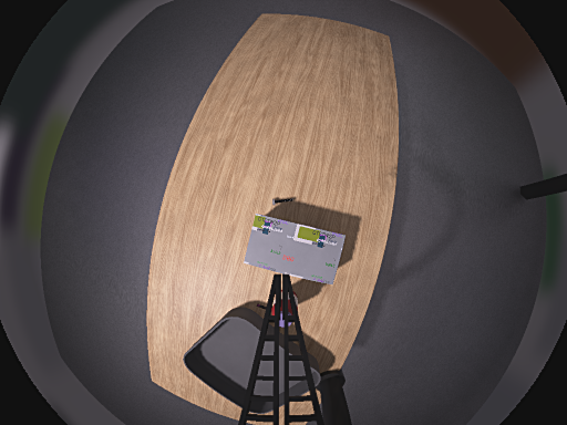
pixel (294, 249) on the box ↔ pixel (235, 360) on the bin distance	38.4cm
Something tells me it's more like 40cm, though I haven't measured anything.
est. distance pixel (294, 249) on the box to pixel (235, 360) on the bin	38.4cm
